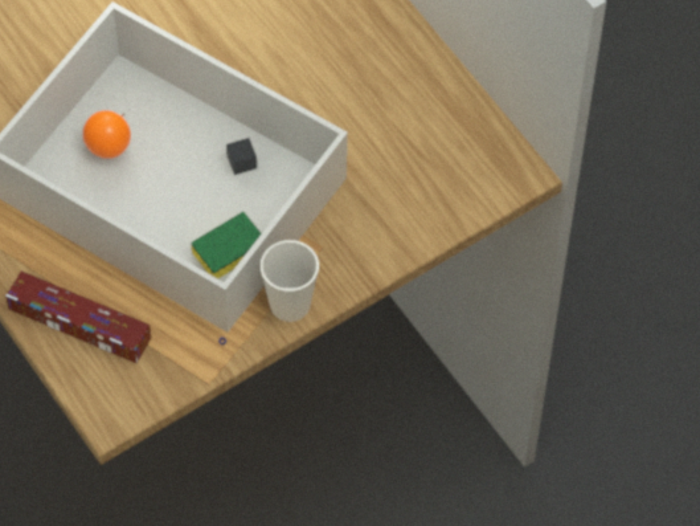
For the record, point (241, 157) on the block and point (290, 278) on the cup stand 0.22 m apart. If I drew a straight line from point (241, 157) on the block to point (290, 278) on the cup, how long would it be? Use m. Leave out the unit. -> 0.22
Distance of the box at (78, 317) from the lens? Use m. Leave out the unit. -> 4.08
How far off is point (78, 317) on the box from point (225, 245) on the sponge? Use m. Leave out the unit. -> 0.25
